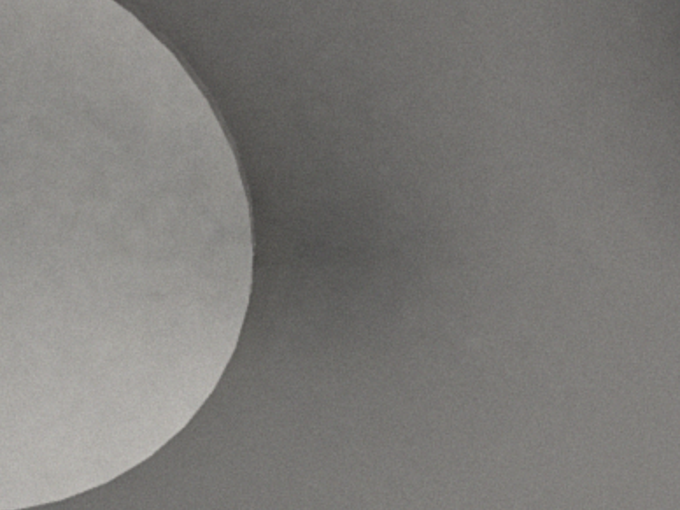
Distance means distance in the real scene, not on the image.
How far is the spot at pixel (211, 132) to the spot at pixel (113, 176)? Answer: The distance is about 0.017 m.
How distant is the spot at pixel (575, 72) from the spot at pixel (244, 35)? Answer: Somewhere around 0.05 m.
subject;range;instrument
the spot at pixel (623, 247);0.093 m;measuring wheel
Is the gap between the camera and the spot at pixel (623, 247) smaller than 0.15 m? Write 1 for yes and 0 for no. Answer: 1
